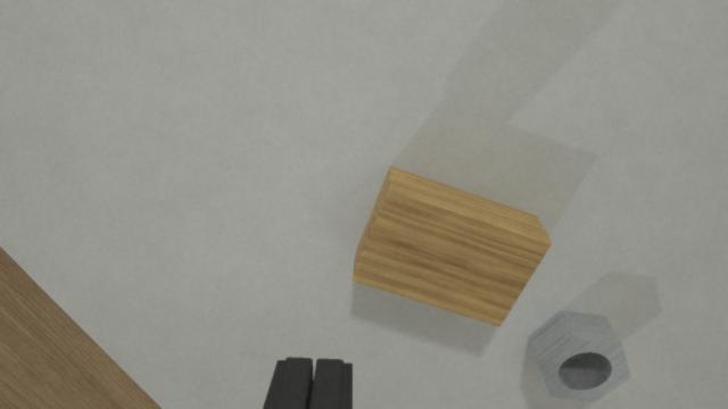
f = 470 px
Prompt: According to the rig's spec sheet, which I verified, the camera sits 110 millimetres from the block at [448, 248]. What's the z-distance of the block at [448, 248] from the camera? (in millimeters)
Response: 110

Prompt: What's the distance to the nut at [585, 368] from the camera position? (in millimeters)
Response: 137

